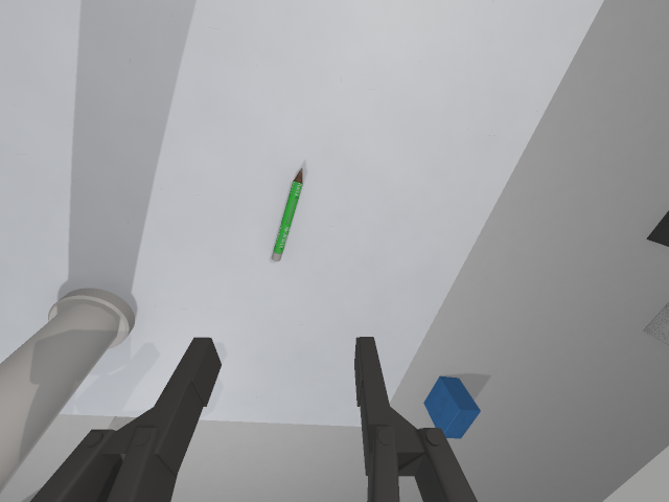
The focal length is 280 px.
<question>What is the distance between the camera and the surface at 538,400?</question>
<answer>219.7 cm.</answer>
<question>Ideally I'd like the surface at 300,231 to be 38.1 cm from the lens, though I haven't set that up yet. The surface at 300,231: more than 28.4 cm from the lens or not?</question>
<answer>Yes.</answer>
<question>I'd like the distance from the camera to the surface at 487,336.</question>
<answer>179 cm.</answer>
